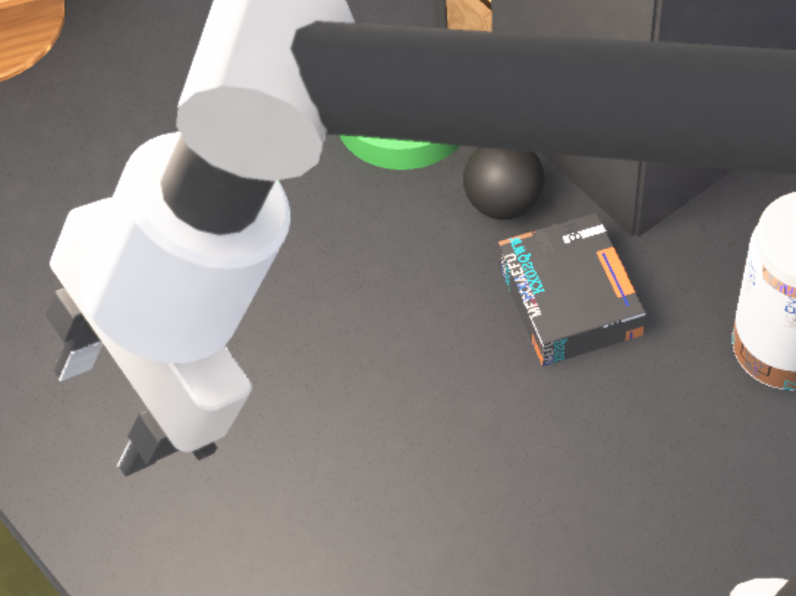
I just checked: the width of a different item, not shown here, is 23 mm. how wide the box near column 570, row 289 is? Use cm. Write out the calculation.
Depth ≈ 112.5 cm
Opposite edges: (519, 310), (622, 266)
Span in pixels = √((622 − 519)² + (310 − 266)²) = 112 px
Focal length ≈ 1690 px
Physical span = depth × span in pixels / focal length = 112.5 × 112 / 1690 = 7.5 cm
